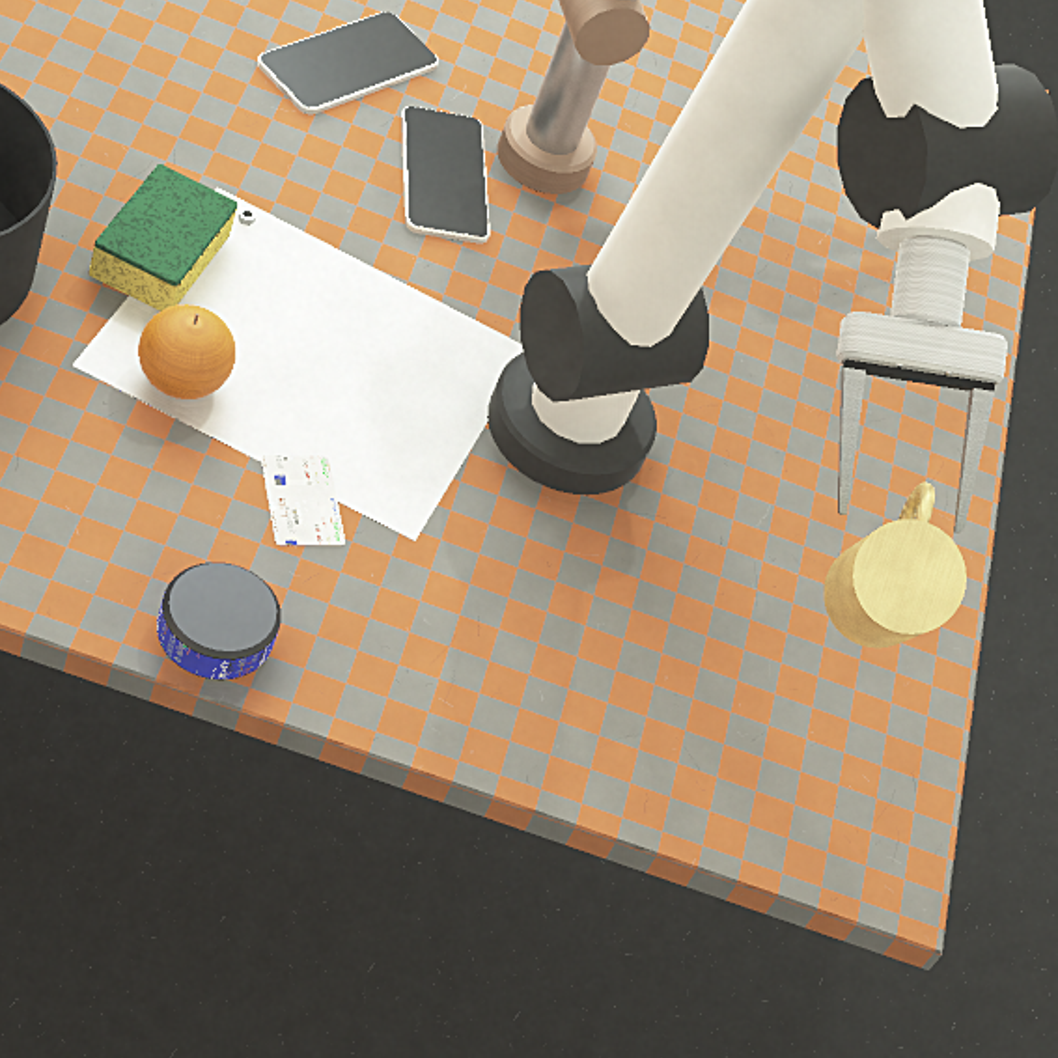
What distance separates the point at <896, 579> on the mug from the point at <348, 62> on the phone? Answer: Approx. 0.89 m.
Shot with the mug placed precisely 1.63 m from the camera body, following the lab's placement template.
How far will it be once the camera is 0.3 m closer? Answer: 1.33 m.
